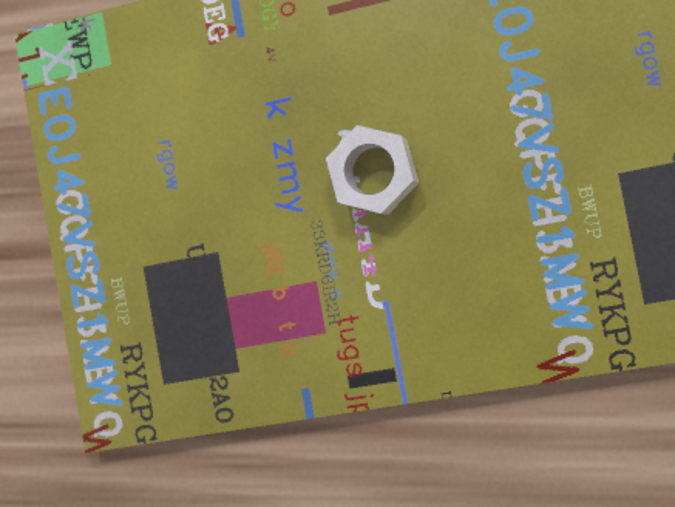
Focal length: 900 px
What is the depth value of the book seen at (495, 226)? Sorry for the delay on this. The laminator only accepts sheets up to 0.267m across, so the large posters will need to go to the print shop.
0.294m
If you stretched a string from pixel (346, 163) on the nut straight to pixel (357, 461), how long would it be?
0.104m
